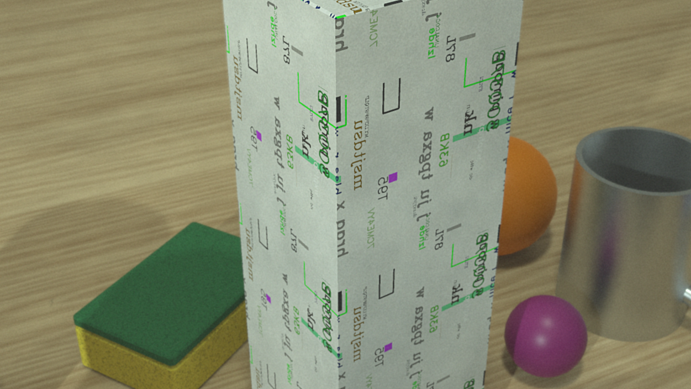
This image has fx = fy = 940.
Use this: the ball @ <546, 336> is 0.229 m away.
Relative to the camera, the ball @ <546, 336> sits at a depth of 0.229 m.
